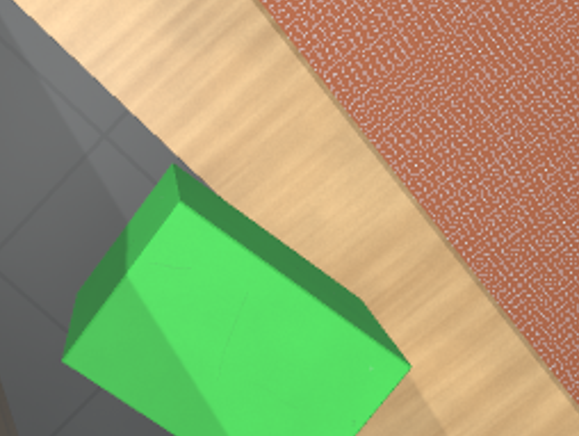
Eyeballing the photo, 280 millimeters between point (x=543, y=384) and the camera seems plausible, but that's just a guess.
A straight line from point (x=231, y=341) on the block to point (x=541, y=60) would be 1083 millimeters long.
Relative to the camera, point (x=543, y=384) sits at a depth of 351 millimeters.
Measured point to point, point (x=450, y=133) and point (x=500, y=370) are 941 millimeters apart.
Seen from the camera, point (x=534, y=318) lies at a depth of 1339 millimeters.
